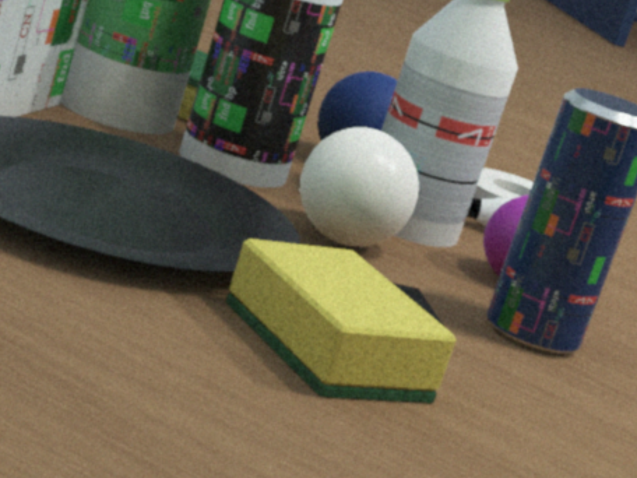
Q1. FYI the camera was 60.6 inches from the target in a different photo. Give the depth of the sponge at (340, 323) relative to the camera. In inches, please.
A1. 30.3

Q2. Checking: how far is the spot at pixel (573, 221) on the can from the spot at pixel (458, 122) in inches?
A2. 5.9

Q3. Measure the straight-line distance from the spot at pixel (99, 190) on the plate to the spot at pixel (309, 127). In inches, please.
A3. 12.5

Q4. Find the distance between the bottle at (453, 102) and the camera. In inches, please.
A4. 40.3

